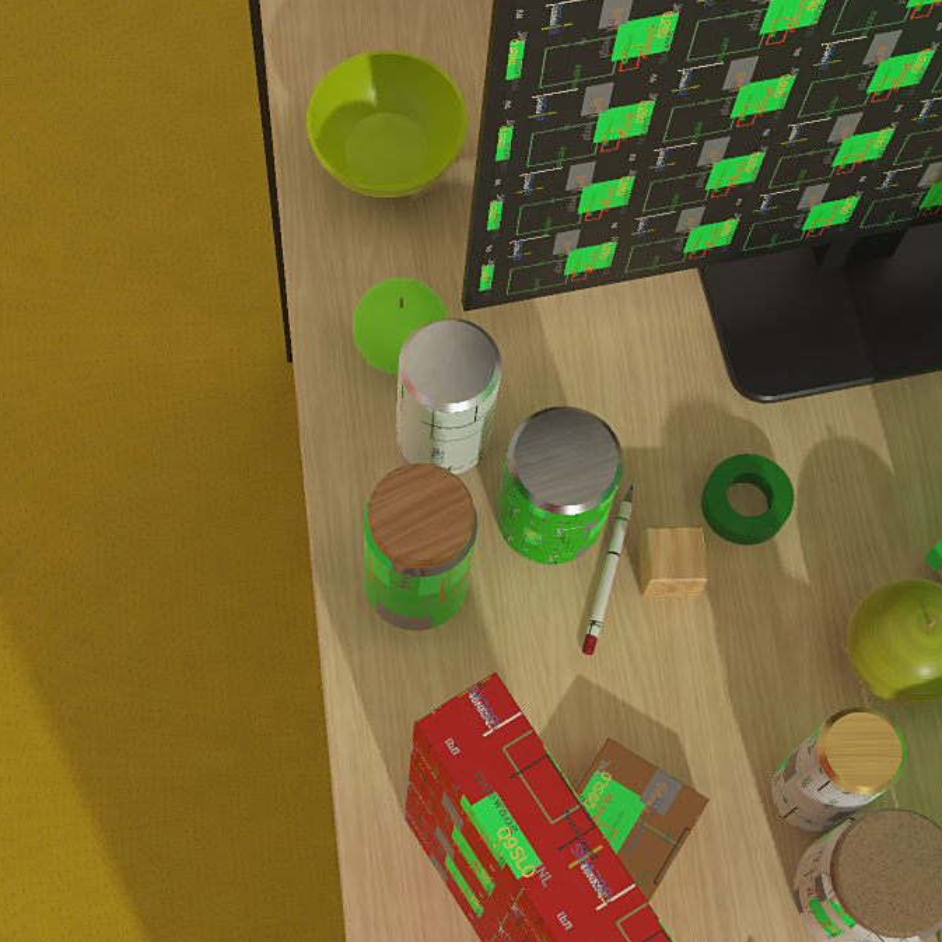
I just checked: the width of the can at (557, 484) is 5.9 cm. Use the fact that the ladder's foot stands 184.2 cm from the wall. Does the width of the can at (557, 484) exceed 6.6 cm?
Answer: Nope
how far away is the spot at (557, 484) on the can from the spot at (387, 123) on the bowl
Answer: Around 30.1 cm
